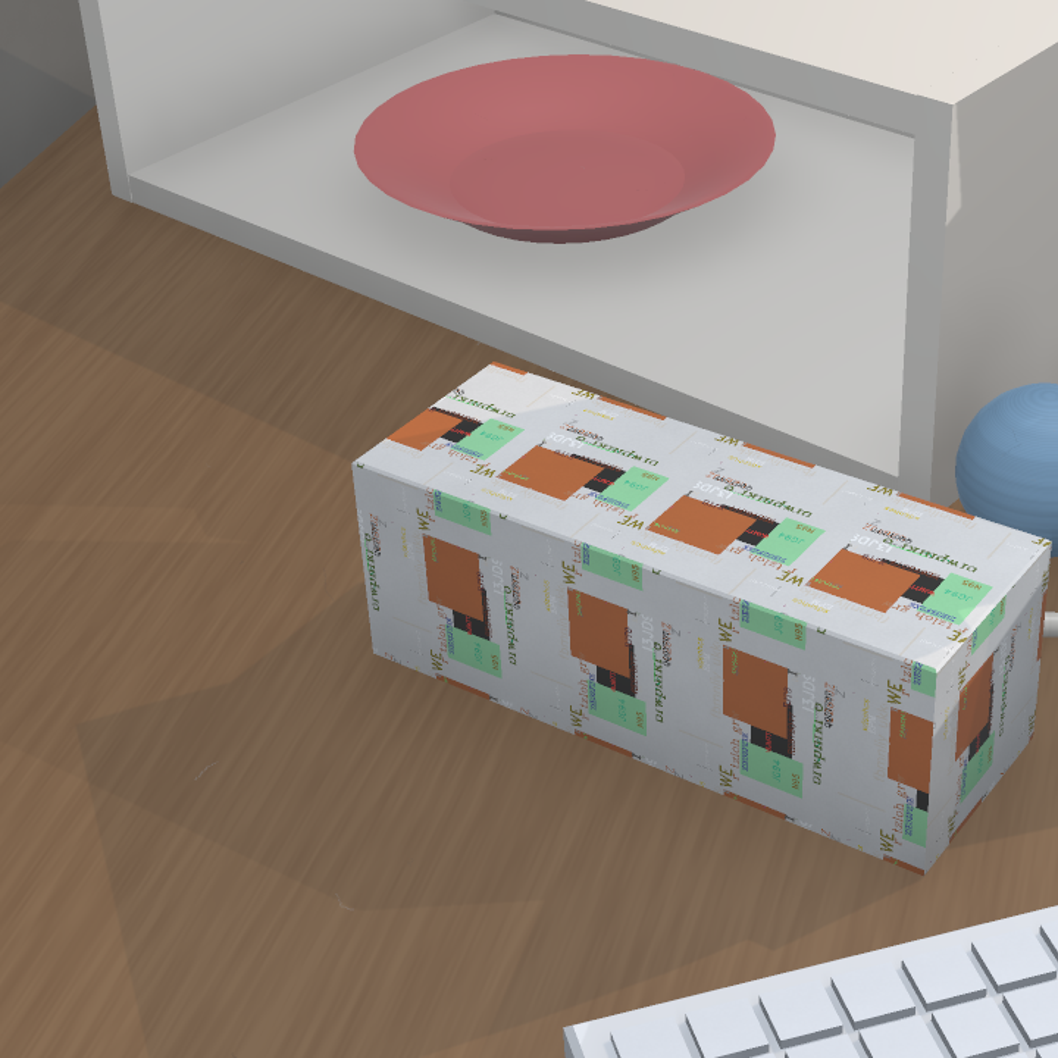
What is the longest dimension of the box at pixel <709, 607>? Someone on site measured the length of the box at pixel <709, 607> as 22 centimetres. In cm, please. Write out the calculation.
Actual span ~ 22.0 cm (as stated)
Answer: 22.0 cm
